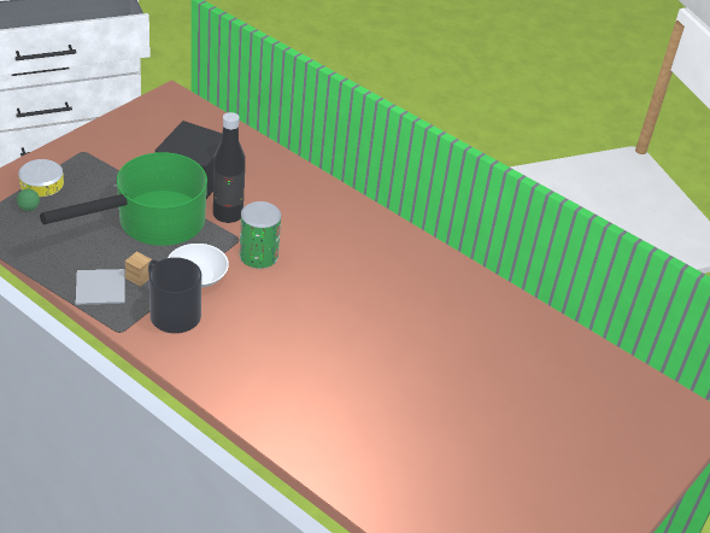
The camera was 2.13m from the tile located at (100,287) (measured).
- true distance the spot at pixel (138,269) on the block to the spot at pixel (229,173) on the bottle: 0.26m.
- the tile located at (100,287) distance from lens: 2.13m.
